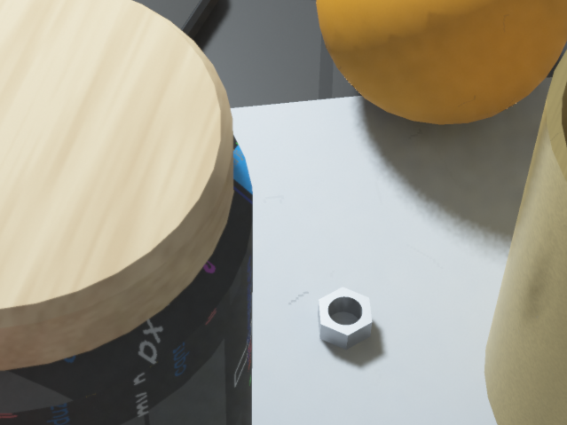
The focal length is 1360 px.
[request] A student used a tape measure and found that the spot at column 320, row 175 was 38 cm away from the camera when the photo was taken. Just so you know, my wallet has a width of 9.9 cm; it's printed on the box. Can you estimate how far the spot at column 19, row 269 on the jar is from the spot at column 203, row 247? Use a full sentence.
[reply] From the spot at column 19, row 269 on the jar to the spot at column 203, row 247 it is 3 cm.
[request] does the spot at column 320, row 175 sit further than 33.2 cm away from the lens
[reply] yes
